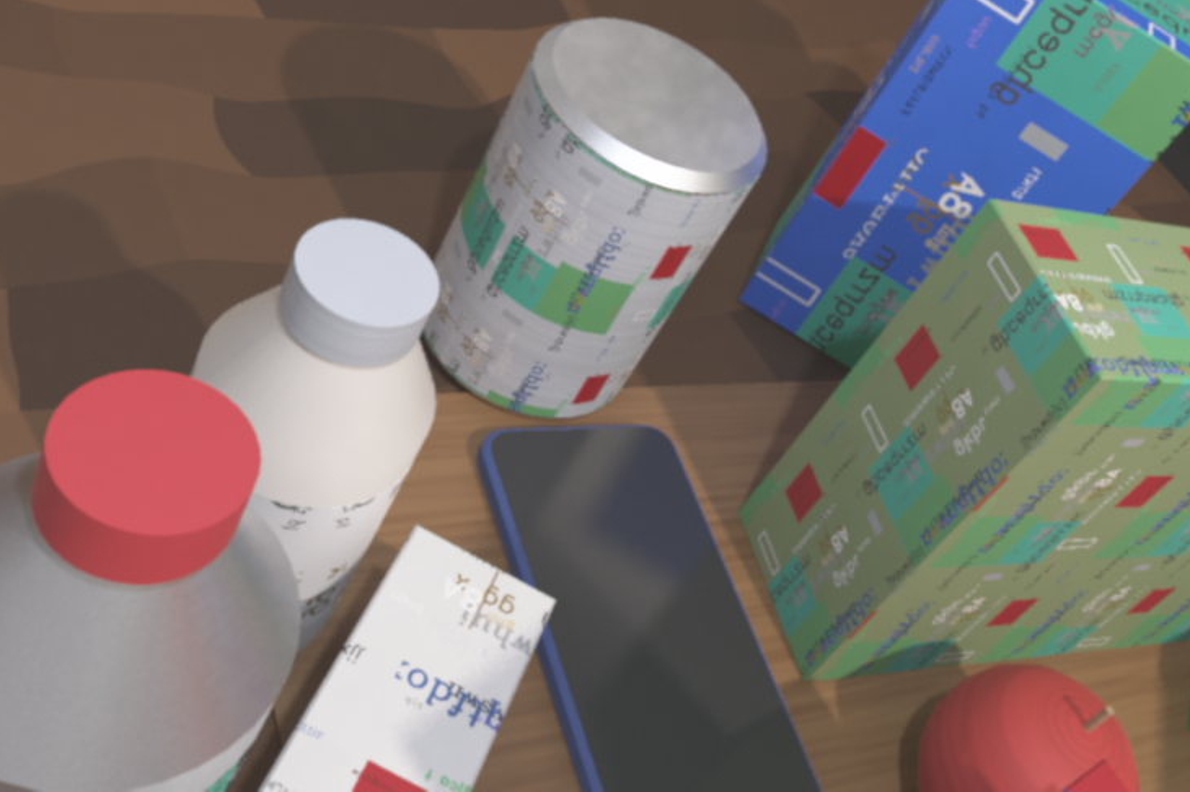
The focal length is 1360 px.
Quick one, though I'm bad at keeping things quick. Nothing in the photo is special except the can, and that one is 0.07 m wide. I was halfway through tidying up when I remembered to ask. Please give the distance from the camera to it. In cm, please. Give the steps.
True span = 7.0 cm (as stated)
Opposite edges: (479, 168), (694, 275)
Span in pixels = sqrt((694 - 479)**2 + (275 - 168)**2) = 240 px
Distance from the camera = focal length * true span / span in pixels = 1360 * 7.0 / 240 = 39.7 cm
